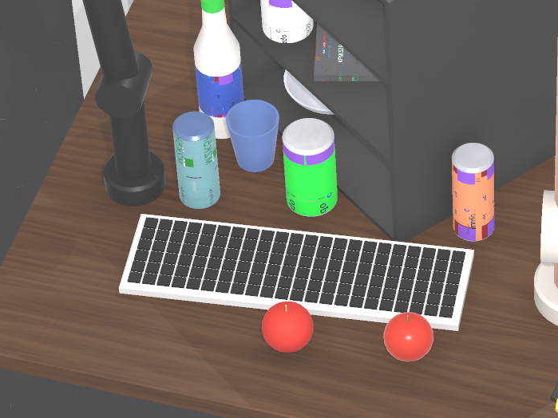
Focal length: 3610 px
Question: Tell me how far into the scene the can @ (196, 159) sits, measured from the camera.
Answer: 15.1 ft

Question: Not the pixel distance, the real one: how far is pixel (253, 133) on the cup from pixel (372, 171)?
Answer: 0.5 ft

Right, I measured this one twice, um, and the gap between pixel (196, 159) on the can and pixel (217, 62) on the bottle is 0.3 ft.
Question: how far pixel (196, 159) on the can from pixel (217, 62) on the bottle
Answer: 0.3 ft

